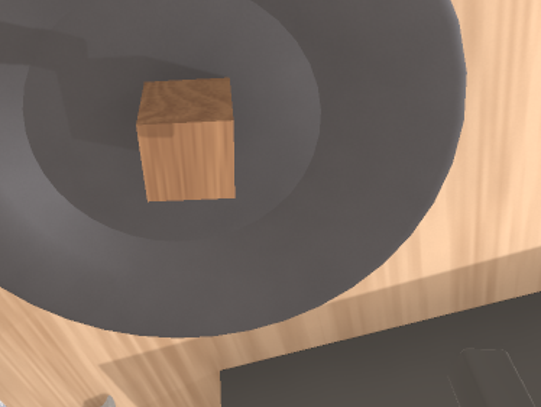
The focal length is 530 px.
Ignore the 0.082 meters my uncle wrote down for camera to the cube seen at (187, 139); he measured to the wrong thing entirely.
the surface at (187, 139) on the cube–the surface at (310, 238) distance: 0.073 meters.
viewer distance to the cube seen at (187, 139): 0.146 meters.
